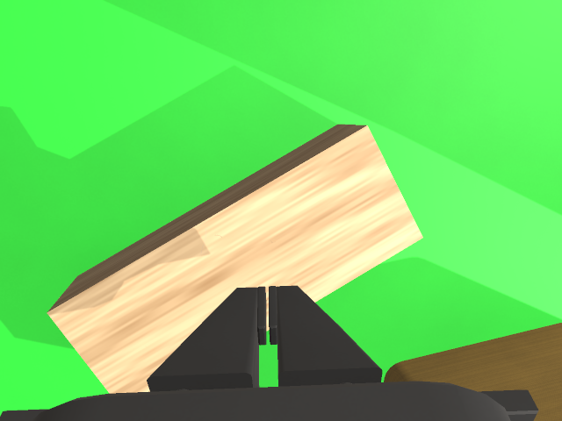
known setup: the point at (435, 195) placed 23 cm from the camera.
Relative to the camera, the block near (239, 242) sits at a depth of 18 cm.
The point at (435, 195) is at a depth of 23 cm.
